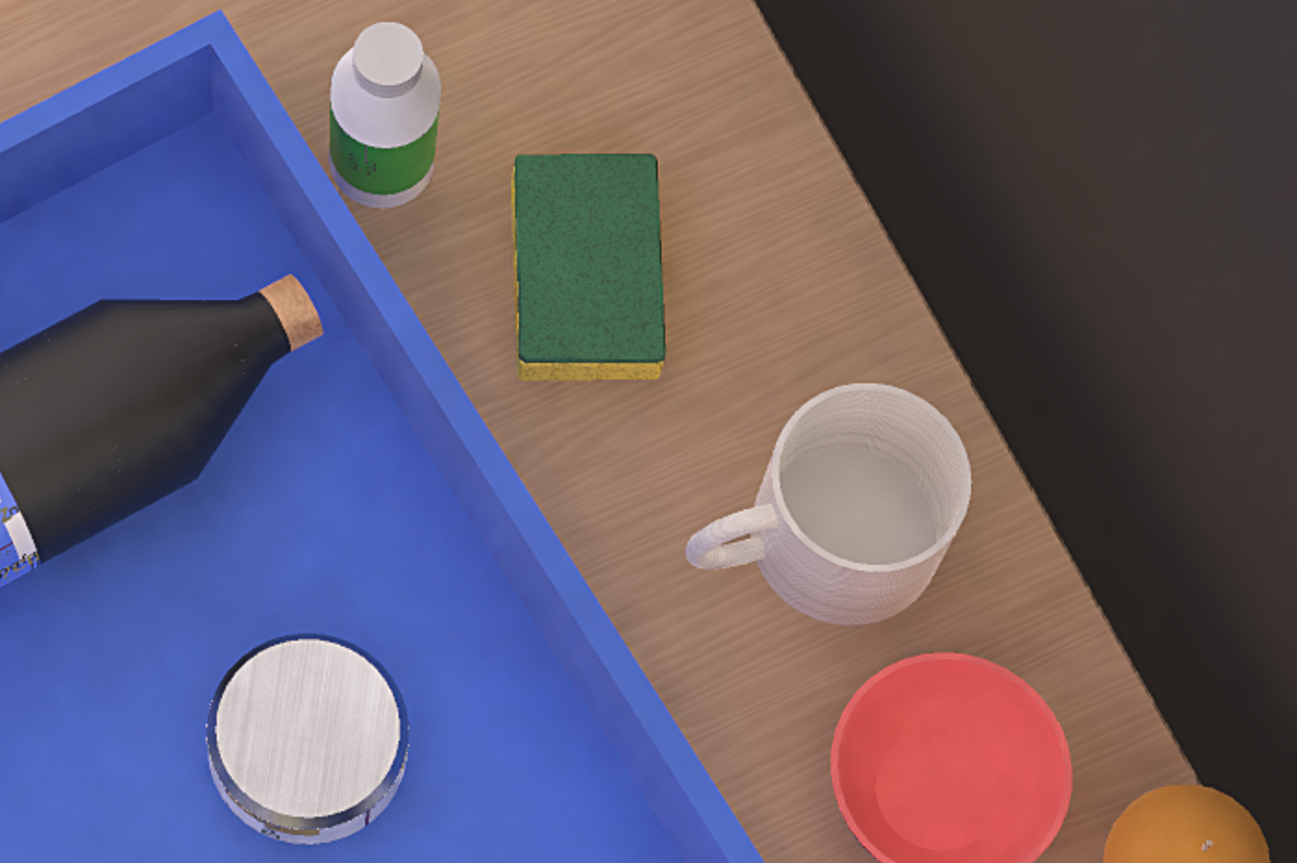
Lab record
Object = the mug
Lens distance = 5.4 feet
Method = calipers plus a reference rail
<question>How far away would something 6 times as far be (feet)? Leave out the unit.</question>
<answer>32.4</answer>
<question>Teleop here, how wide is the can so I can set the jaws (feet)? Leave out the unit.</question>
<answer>0.3</answer>
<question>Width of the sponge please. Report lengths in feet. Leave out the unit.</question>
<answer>0.2</answer>
